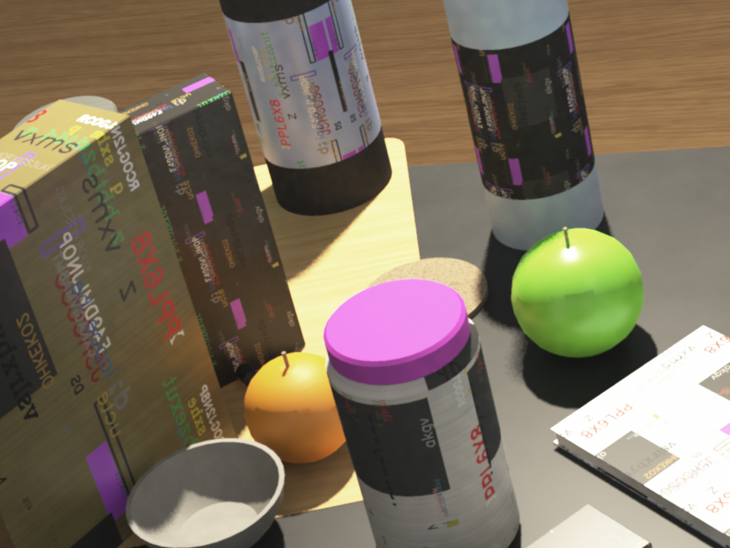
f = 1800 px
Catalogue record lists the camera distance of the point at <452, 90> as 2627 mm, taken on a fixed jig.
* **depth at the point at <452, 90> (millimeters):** 2627
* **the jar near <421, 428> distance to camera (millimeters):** 783
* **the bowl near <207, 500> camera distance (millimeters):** 915
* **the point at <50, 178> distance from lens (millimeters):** 824
